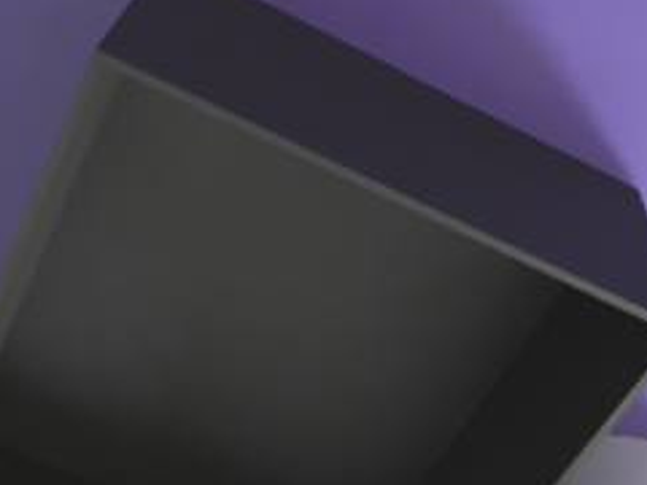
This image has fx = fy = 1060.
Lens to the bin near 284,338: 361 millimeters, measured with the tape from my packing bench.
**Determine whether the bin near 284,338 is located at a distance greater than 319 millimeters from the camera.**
Yes.

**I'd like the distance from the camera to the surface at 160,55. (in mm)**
247 millimeters.

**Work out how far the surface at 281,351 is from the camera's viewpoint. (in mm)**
364 millimeters.

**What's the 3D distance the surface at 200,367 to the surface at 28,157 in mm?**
91 millimeters.

